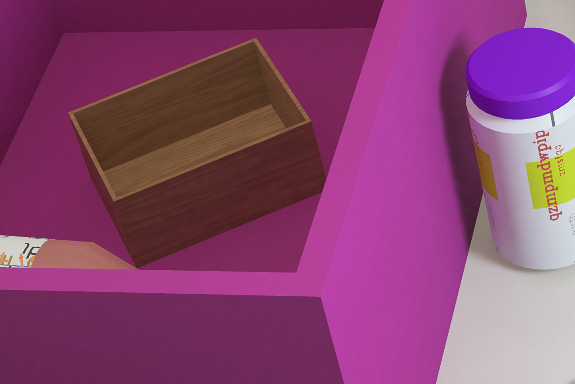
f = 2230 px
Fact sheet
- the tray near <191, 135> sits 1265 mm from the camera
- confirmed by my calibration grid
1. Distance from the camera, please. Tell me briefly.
1265 mm.
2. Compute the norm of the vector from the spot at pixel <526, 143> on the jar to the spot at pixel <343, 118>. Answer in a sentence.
I get 201 mm.
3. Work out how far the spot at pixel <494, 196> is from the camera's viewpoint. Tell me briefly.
Depth: 1110 mm.
